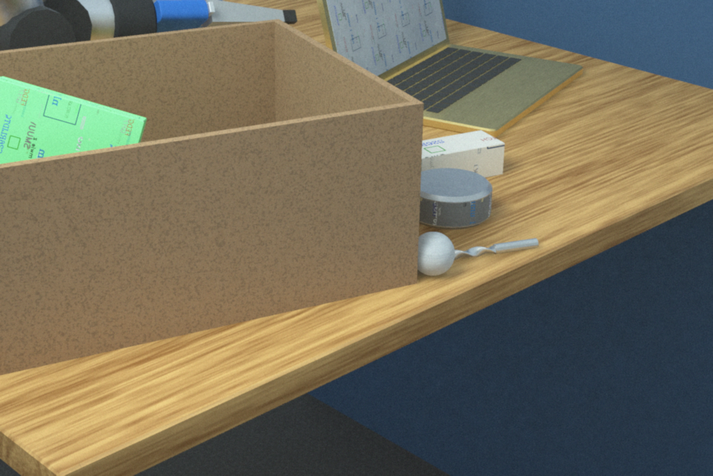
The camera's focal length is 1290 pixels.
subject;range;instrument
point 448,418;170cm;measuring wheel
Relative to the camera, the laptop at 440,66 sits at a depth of 129.7cm.
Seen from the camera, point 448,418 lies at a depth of 170cm.
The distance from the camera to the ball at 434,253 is 86.5cm.
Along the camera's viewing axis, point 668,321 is 139.2cm out.
